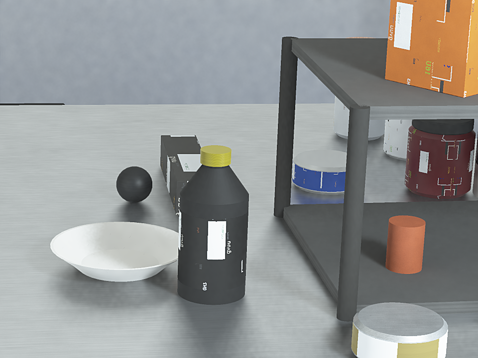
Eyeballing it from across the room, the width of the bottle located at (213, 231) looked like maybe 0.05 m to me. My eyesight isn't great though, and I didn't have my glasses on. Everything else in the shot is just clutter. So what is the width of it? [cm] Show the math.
Depth ≈ 135.2 cm
Edges: (178, 223), (247, 226)
Size in the image = √((247 - 178)² + (226 - 223)²) = 69 px
Focal length ≈ 1390 px
True size = depth × size in the image / focal length = 135.2 × 69 / 1390 = 6.7 cm
